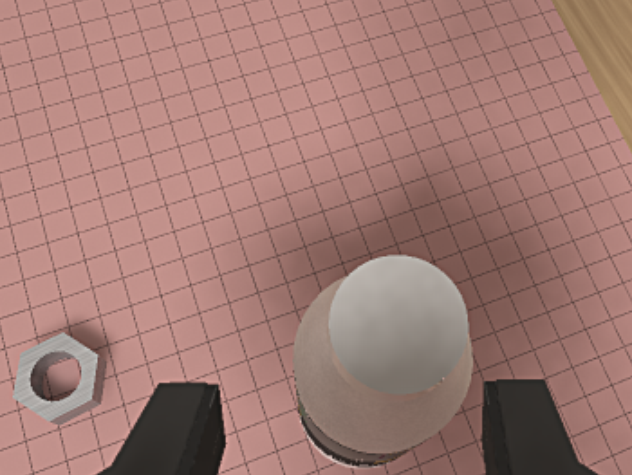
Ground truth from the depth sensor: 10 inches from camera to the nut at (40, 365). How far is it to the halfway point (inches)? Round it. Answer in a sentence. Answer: That would be 5 inches.
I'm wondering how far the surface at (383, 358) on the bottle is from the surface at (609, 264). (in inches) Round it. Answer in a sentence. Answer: The distance from the surface at (383, 358) on the bottle to the surface at (609, 264) is 6 inches.
